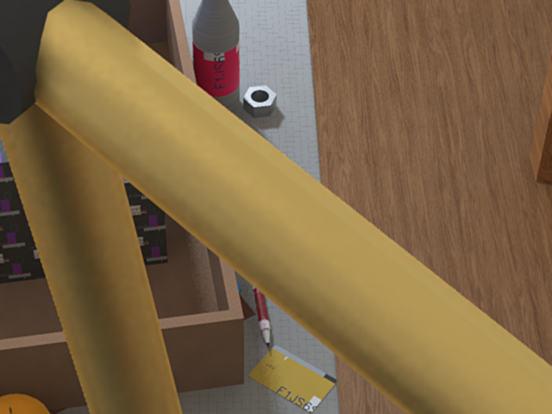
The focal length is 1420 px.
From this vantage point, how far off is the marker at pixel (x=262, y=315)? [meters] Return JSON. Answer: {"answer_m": 1.64}
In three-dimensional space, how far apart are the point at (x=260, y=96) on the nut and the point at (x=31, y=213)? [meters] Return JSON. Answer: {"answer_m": 0.843}
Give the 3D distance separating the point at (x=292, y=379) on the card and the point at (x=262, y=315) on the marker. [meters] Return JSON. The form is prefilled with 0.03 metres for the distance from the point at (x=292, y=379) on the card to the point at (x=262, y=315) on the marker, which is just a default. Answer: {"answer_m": 0.089}
